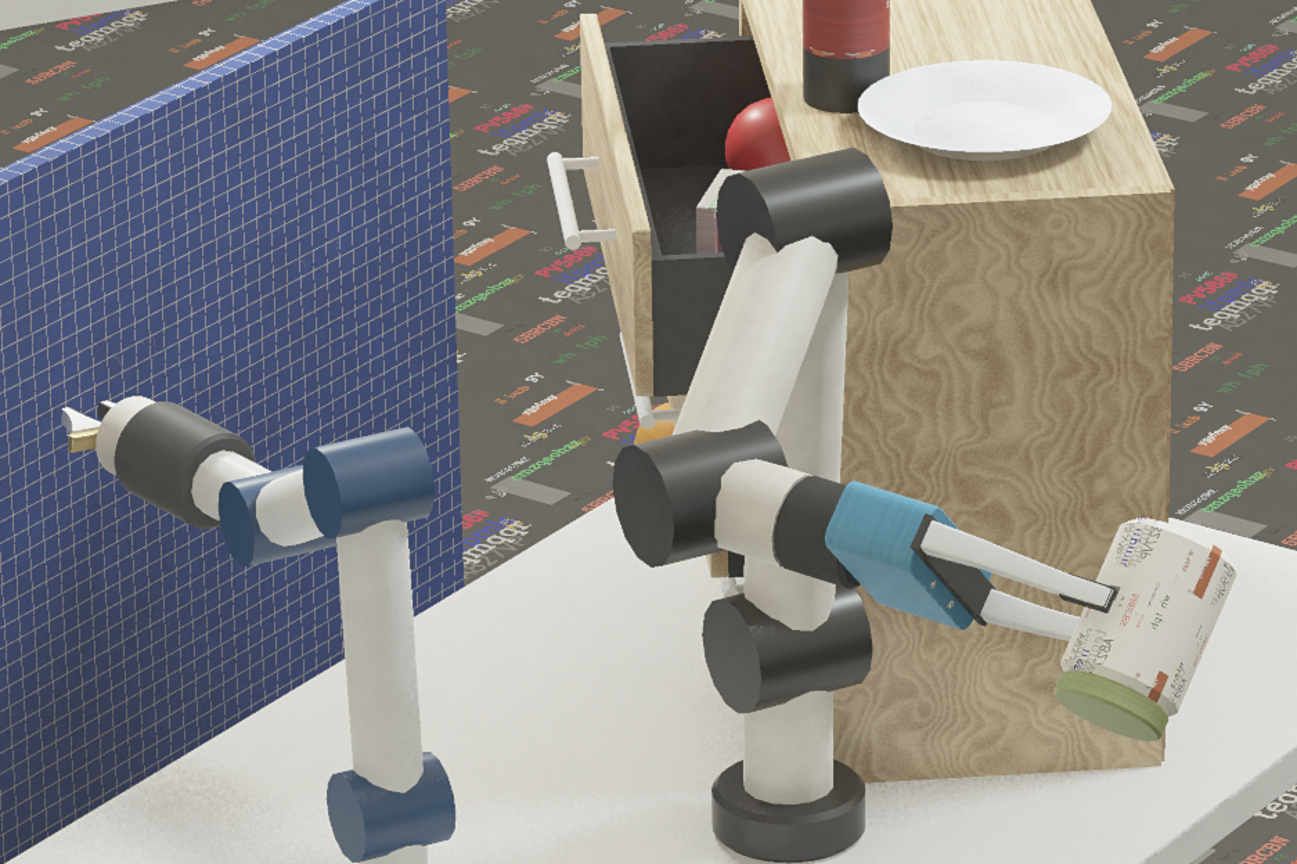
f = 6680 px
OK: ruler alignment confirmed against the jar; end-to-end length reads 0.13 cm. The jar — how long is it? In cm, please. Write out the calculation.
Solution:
0.13 cm can't be right, so I'll go by the picture.
Distance from the camera ≈ 403.5 cm
Edge pixels: (1102, 726), (1187, 530)
Size in pixels = √((1187 - 1102)² + (726 - 530)²) = 214 px
Real size = distance from the camera · size in pixels / focal length = 403.5 · 214 / 6680 = 12.9 cm
